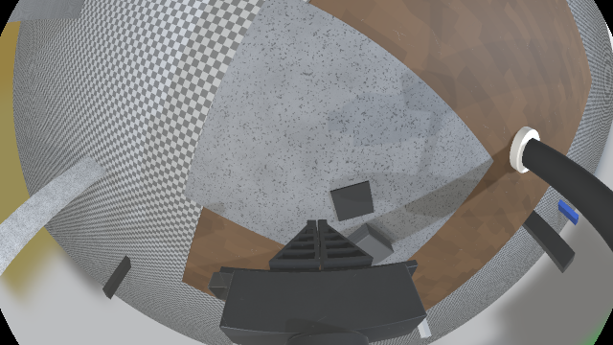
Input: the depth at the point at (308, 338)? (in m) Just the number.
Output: 0.072
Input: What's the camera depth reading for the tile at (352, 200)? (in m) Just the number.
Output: 0.293
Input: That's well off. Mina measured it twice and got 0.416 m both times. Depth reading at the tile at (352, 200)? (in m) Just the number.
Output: 0.416
